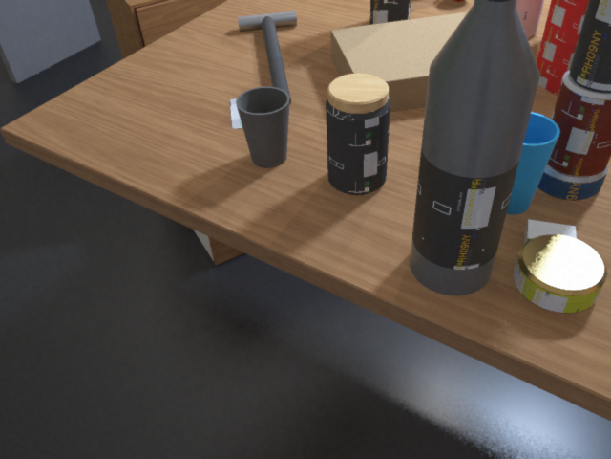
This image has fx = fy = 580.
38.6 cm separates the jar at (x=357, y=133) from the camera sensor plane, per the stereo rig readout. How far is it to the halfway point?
19.3 cm
